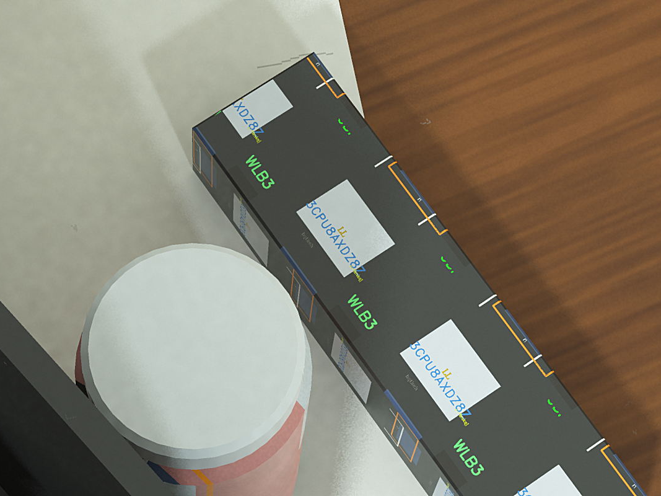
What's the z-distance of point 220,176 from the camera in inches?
It's roughly 26.8 inches from the lens.
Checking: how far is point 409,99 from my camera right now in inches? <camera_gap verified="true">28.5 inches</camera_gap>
28.5 inches from the camera.
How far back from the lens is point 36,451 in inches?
21 inches.
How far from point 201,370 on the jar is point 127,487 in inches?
I get 4.3 inches.
